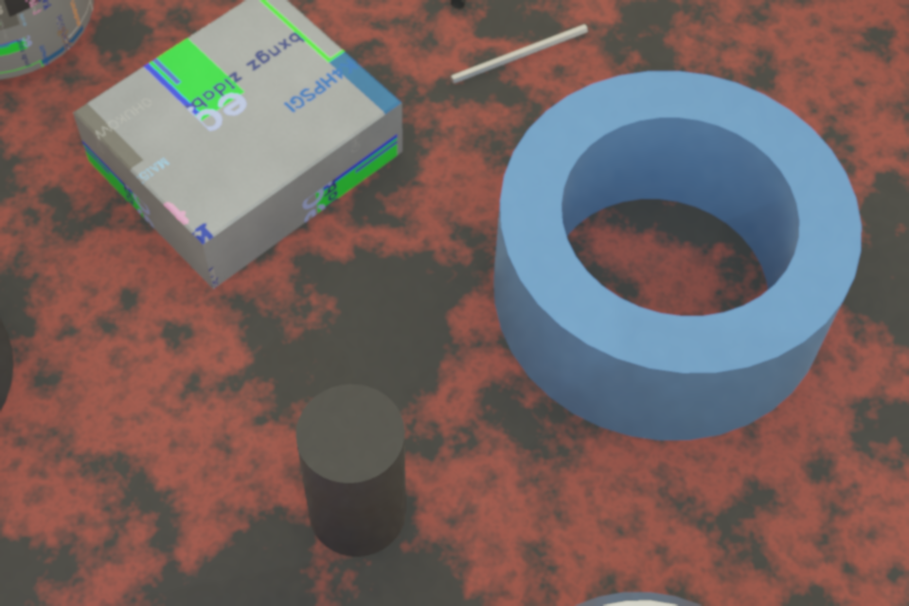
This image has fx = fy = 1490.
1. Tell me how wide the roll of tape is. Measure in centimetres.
~11.2cm
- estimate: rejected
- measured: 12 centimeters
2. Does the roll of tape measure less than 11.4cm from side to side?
no
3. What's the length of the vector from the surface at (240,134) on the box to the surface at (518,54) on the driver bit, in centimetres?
~12.6cm
